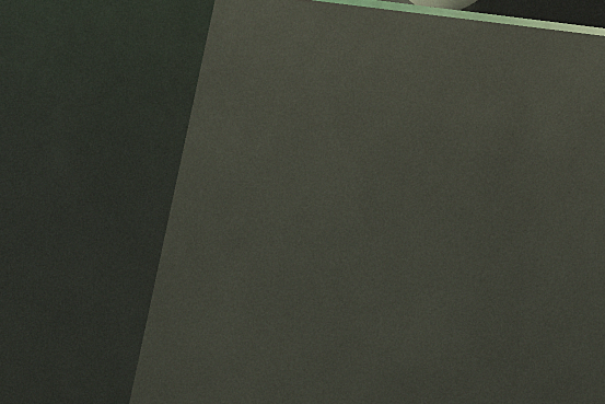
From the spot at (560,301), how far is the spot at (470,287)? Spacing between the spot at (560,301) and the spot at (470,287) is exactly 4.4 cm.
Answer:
4.4 cm
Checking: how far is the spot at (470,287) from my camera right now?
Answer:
Approx. 92.5 cm
